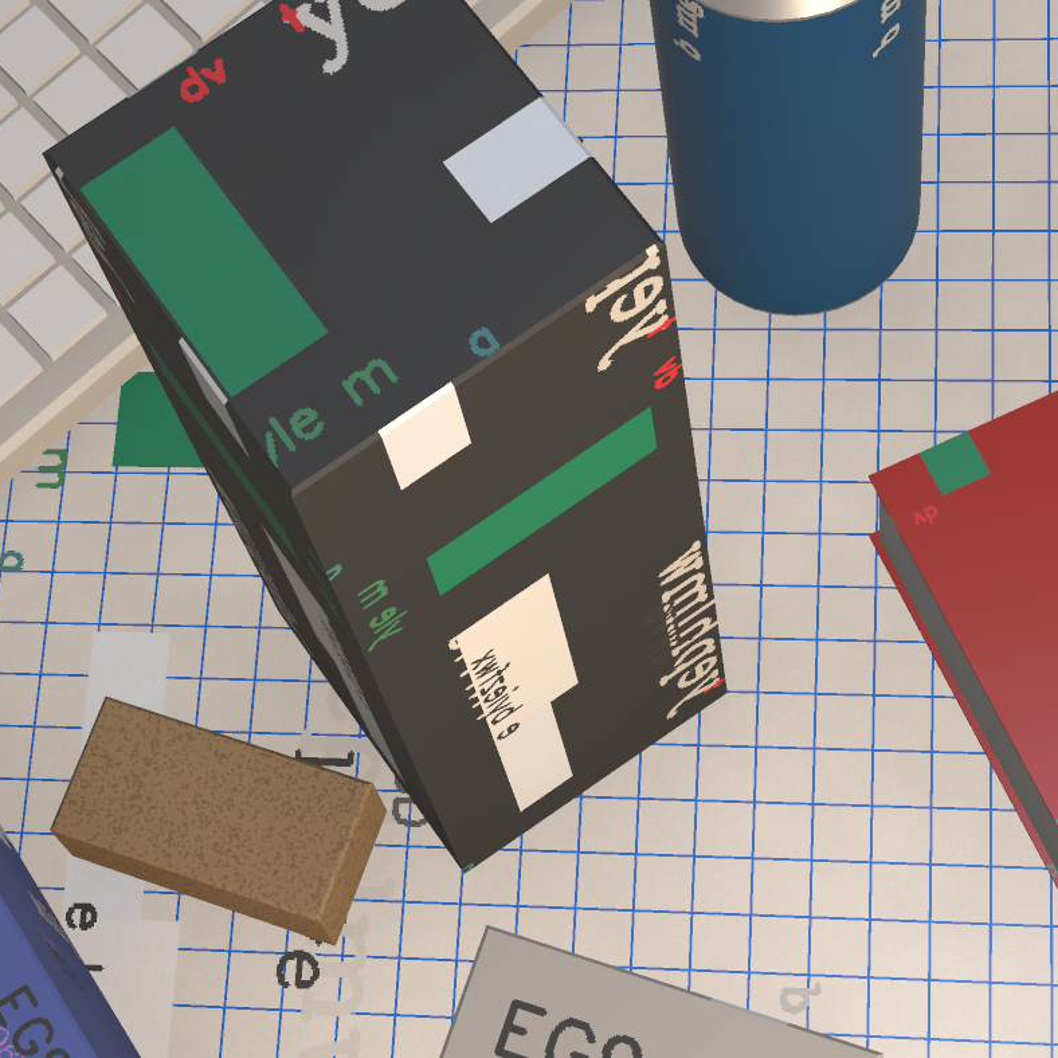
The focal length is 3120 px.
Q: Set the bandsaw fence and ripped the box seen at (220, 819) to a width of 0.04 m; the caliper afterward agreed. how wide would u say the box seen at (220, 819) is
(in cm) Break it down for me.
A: Actual span = 4.0 cm (given)
Answer: 4.0 cm
